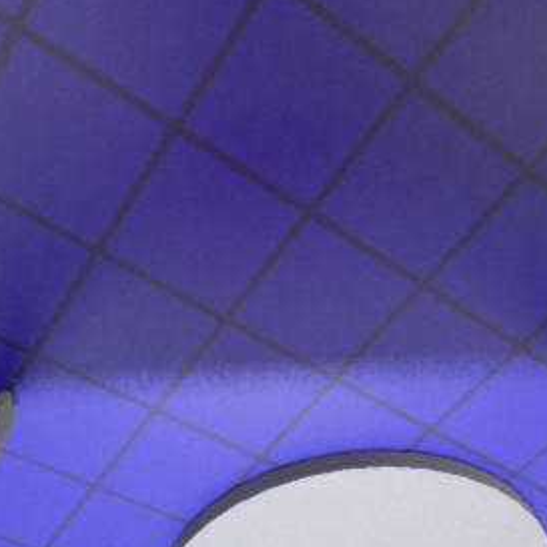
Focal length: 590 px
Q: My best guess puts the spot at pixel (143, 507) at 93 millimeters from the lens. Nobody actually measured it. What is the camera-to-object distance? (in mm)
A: About 123 millimeters.
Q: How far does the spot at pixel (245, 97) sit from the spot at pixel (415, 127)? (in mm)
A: Looks like 25 millimeters.
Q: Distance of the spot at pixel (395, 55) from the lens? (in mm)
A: Approximately 81 millimeters.
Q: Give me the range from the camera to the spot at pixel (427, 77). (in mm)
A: 83 millimeters from the camera.
